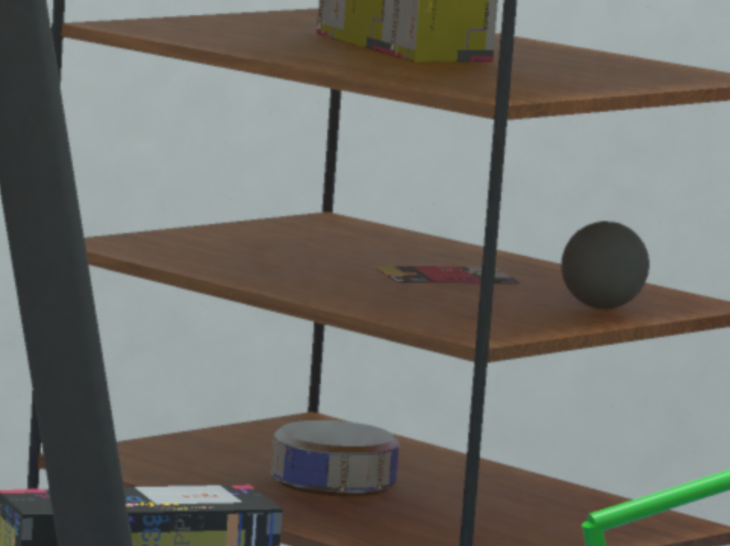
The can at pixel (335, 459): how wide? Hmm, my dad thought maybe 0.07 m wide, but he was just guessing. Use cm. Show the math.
Distance from the camera ~ 263.8 cm
Edge pixels: (273, 458), (397, 458)
Apparent size = 397 - 273 = 124 px
Focal length ~ 3910 px
Physical size = distance from the camera * apparent size / focal length = 263.8 * 124 / 3910 = 8.4 cm
